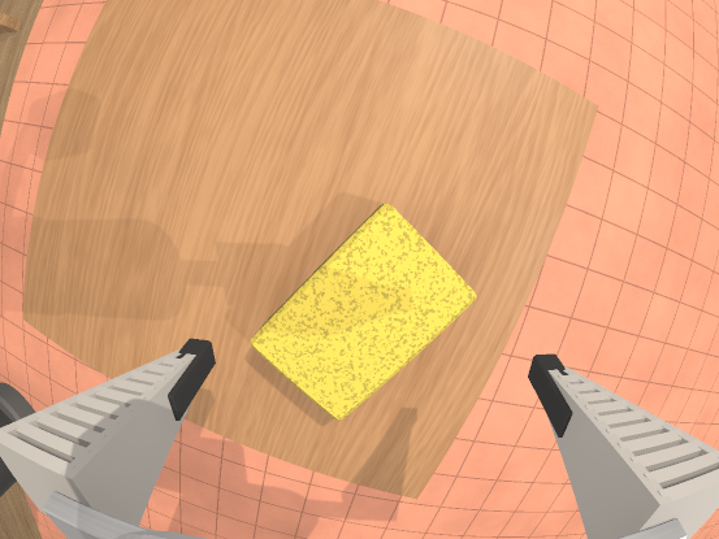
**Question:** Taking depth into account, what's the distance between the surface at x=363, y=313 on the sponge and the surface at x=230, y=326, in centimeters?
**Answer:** around 7.8 cm

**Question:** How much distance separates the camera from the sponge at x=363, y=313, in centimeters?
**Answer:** around 16.4 cm

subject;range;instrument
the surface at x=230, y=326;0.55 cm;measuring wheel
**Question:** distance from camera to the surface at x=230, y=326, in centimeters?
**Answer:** Roughly 19.5 cm. The 0.55 cm figure must have the wrong number or unit.

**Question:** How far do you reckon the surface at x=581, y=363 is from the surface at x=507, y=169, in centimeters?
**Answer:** around 12.4 cm

